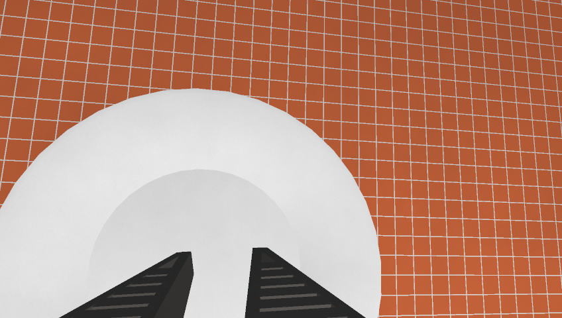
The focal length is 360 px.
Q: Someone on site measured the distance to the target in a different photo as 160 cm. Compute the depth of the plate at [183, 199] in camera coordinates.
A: 19 cm.
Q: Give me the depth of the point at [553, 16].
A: 25.8 cm.
